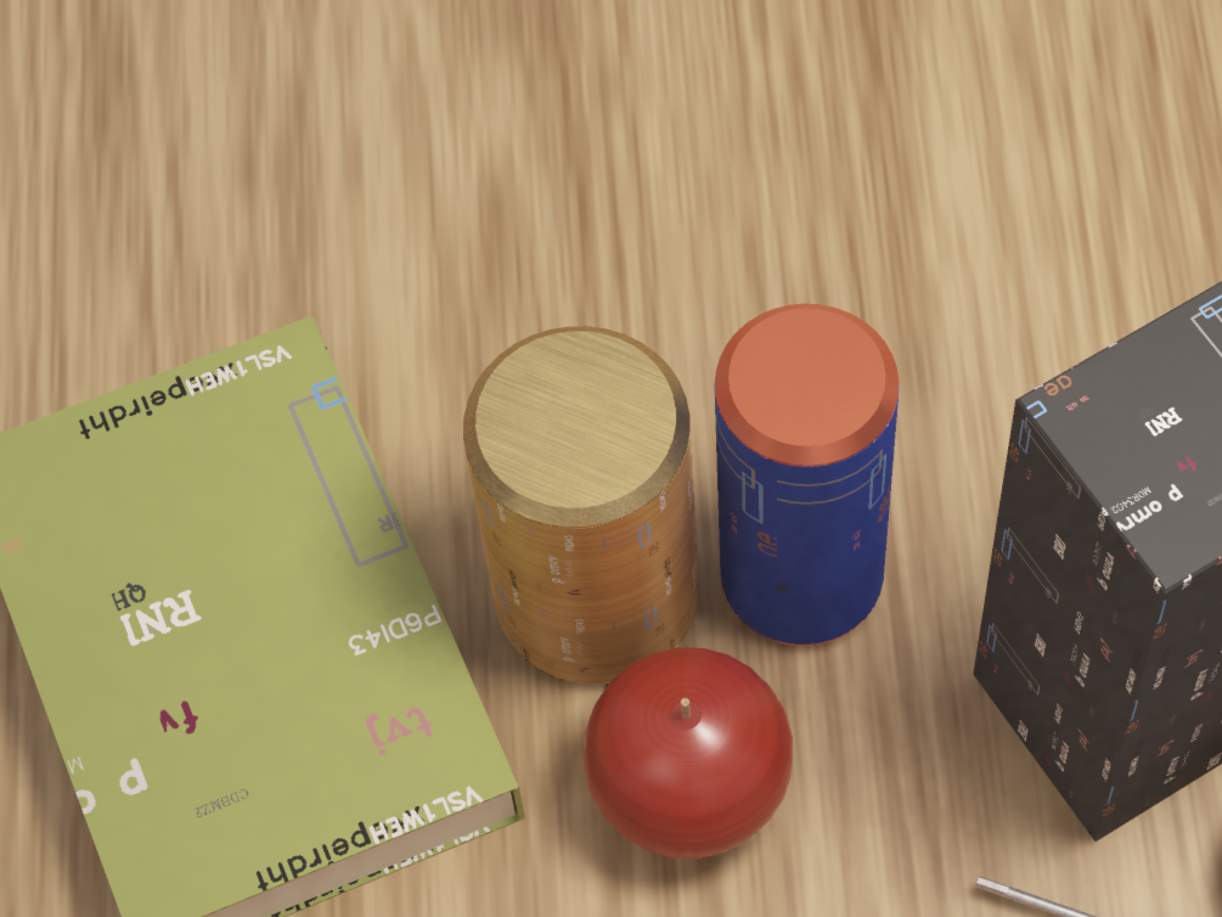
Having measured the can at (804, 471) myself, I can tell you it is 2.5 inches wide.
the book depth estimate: 46.3 inches
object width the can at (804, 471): 2.5 inches
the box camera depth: 38.3 inches
